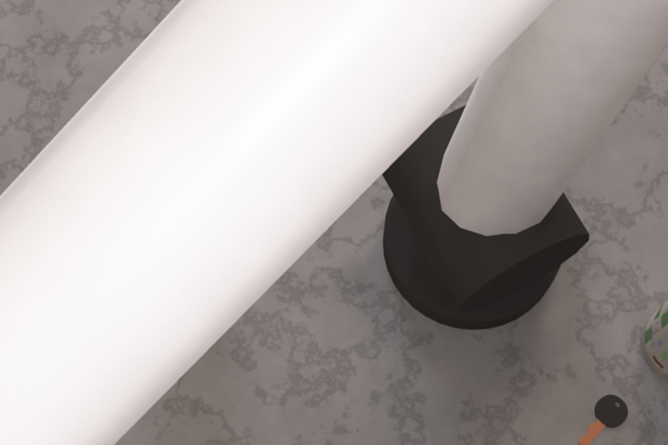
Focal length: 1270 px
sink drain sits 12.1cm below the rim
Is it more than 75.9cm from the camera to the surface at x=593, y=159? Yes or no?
Yes
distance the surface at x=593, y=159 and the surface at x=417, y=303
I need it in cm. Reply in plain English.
As the crow flies, the surface at x=593, y=159 to the surface at x=417, y=303 is 18.7cm.
